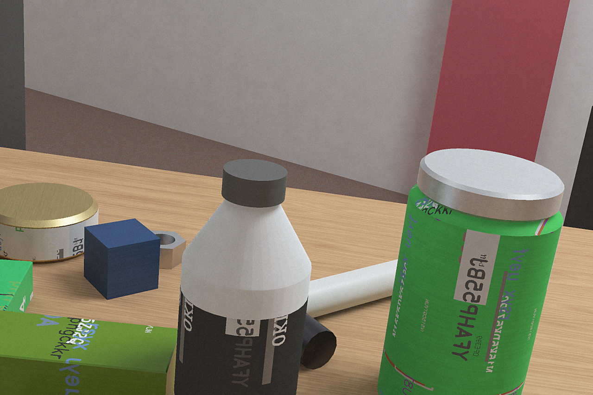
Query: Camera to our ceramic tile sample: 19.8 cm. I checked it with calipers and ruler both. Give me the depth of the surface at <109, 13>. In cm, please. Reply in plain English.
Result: About 330.6 cm.
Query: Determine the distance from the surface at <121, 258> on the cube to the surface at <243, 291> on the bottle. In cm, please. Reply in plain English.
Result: Around 21 cm, point to point.
